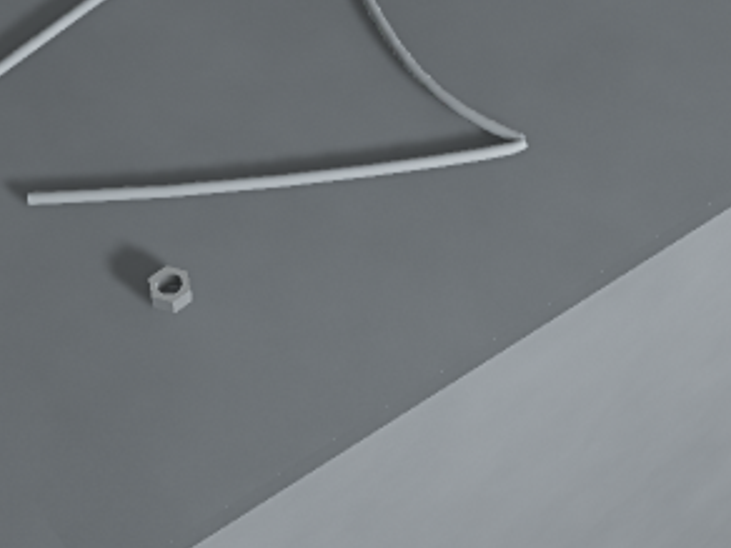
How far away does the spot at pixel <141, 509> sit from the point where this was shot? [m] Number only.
0.42

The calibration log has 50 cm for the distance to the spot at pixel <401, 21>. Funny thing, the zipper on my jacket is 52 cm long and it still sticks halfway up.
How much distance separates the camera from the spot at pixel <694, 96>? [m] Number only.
0.483

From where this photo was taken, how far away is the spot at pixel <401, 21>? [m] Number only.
0.5

